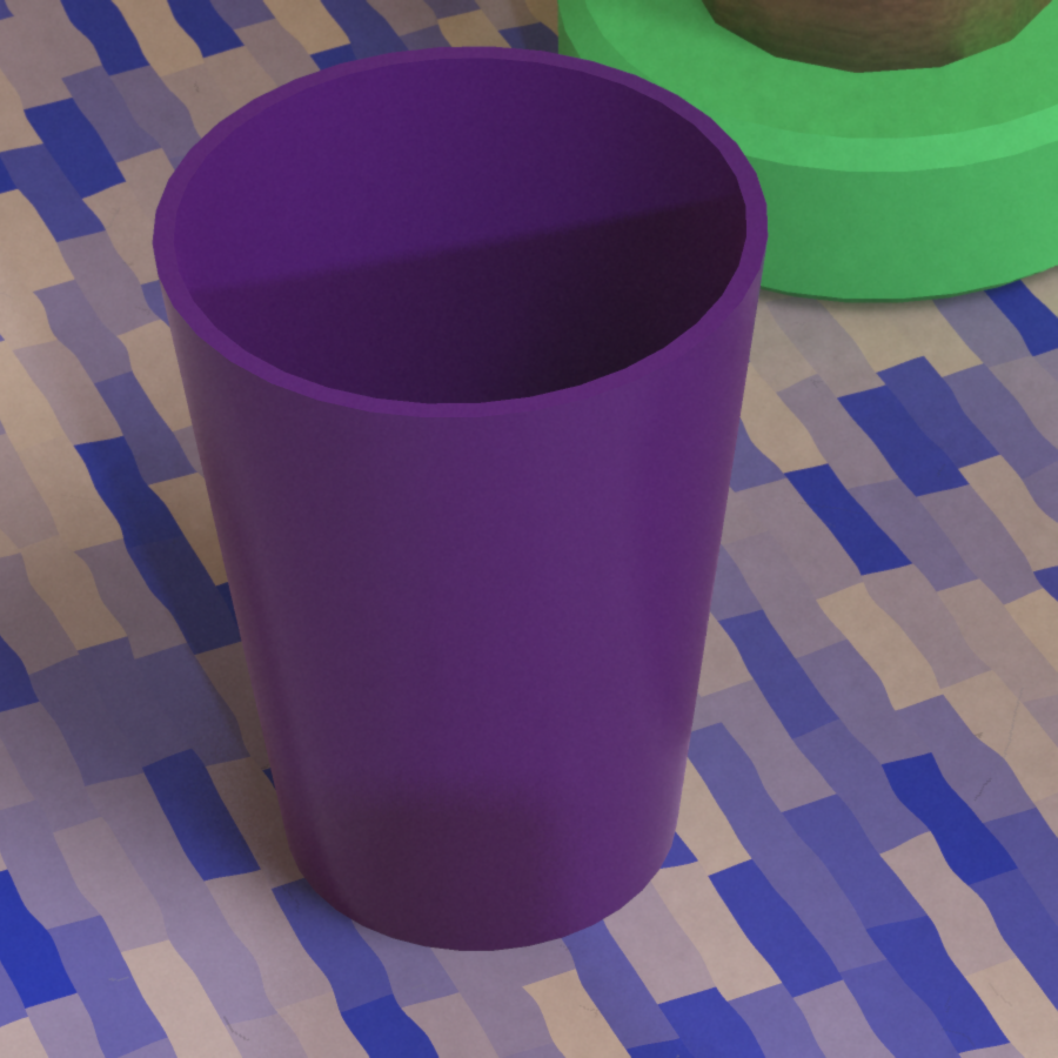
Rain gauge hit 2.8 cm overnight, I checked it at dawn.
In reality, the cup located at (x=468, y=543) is 7.6 cm wide.
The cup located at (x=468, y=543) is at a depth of 73.7 cm.
